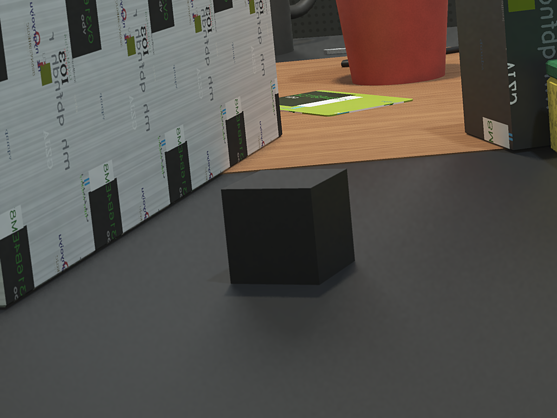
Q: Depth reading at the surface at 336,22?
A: 2.652 metres.
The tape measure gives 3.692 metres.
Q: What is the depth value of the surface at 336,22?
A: 3.692 metres.
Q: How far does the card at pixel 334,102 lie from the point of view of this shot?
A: 1.17 metres.
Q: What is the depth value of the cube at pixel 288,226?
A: 0.654 metres.
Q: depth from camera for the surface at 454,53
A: 1.423 metres.
